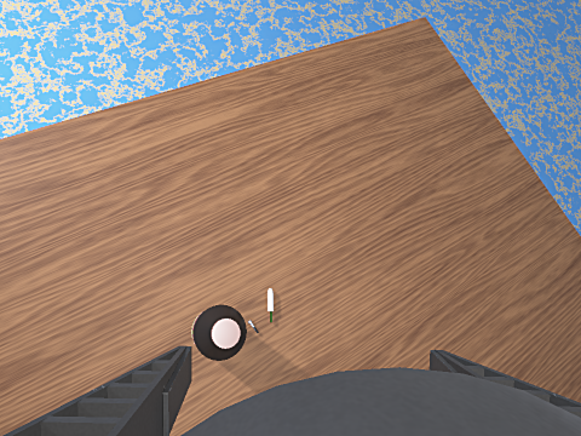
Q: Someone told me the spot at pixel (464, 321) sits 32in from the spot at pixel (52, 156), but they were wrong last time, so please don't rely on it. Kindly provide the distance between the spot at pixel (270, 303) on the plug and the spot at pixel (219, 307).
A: 6.6in.
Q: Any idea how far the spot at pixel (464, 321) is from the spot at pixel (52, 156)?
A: 31.8in.
